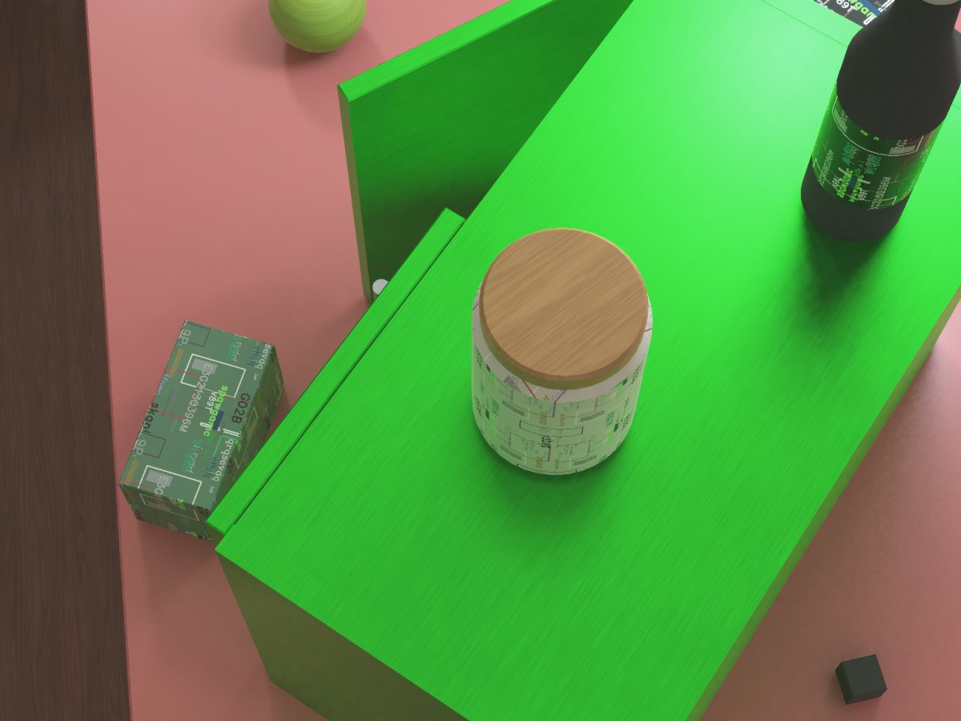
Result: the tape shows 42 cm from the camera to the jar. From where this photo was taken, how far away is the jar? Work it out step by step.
Depth: about 42.0 cm (your figure)
So the depth is 42.0 cm.
